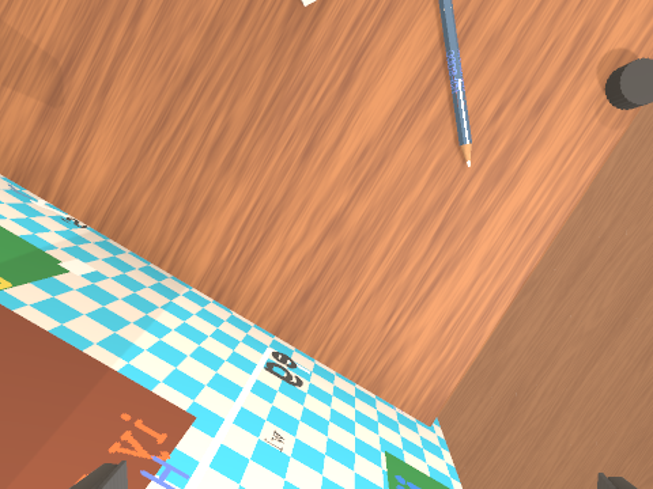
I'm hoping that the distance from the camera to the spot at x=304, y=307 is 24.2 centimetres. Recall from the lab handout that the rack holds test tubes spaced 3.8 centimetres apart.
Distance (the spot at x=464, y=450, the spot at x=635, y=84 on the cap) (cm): 124.4
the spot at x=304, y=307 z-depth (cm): 31.8
